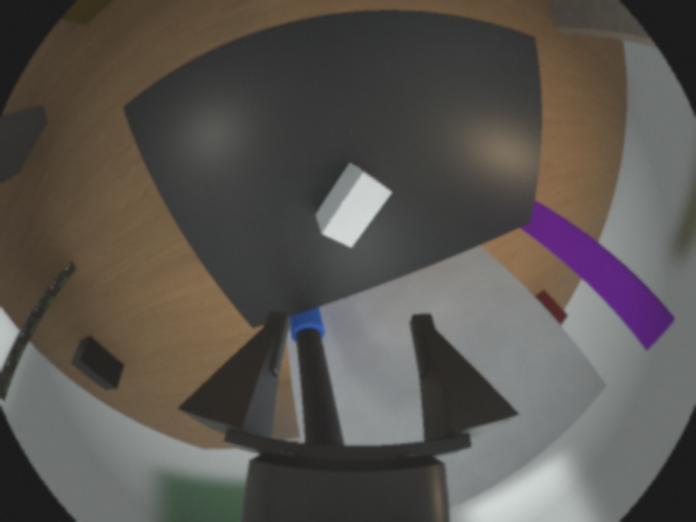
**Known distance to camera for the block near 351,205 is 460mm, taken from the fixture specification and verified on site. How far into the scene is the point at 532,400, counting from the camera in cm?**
56.8 centimetres

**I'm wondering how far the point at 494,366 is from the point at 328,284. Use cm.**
72.6 centimetres

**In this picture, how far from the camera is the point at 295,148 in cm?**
45.5 centimetres

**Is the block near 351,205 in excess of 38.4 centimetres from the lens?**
yes

